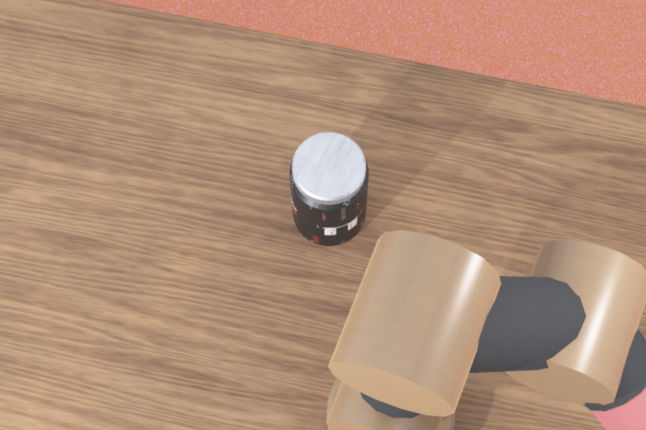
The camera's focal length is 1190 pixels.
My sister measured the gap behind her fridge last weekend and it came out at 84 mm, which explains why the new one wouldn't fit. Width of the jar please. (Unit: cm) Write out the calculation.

Distance ≈ 119.9 cm
Opposite edges: (291, 189), (367, 189)
Size in the image = 367 - 291 = 76 px
True size = distance · size in the image / focal length = 119.9 · 76 / 1190 = 7.7 cm
